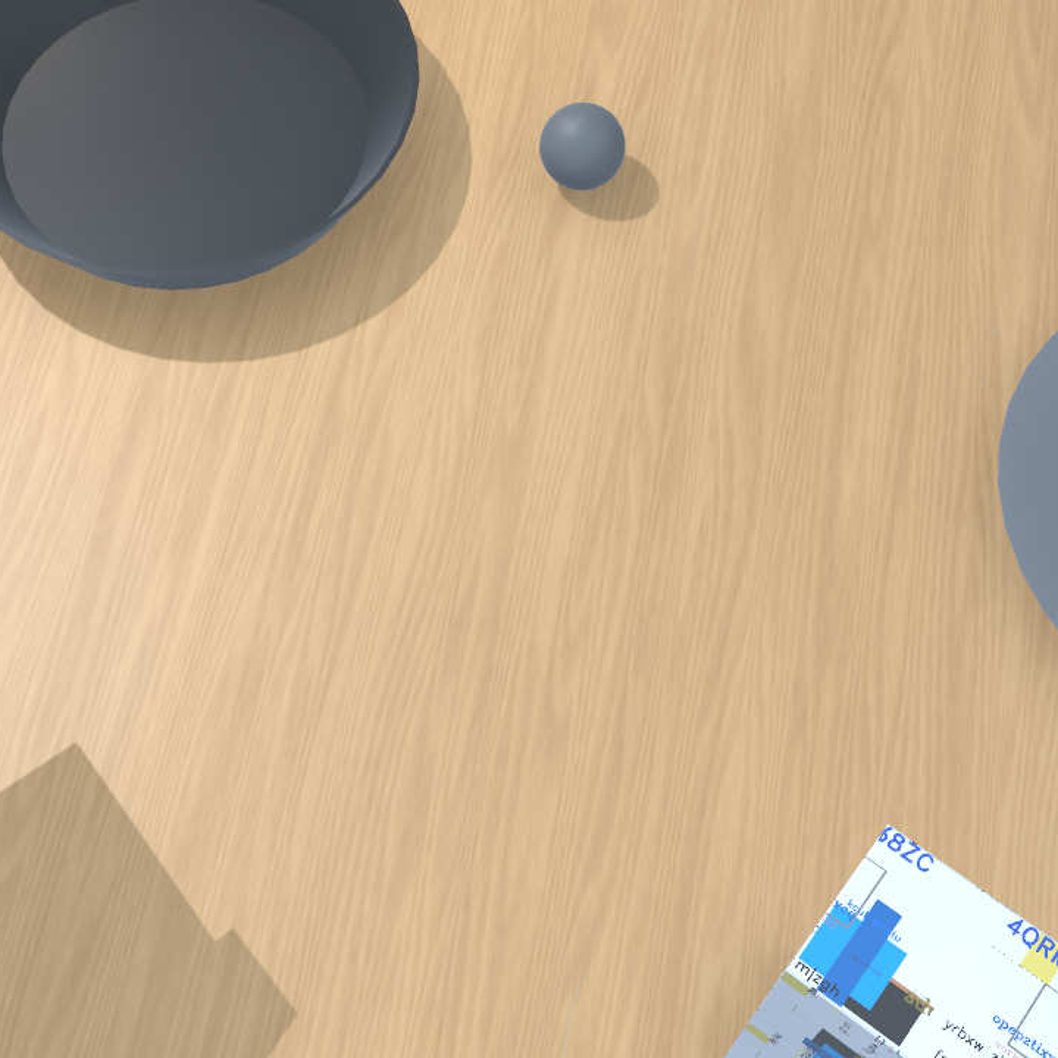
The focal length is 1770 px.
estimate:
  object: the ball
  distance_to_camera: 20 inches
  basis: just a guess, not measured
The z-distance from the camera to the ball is 33.7 inches.
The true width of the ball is 1.6 inches.
